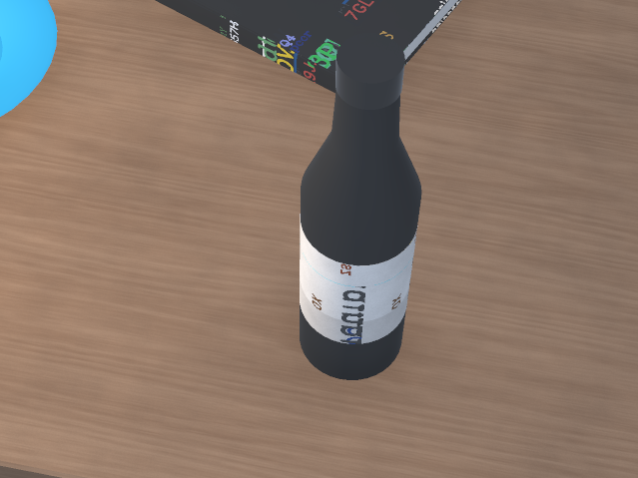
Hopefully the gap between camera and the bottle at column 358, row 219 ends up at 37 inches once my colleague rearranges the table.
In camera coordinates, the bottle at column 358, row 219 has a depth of 24 inches.
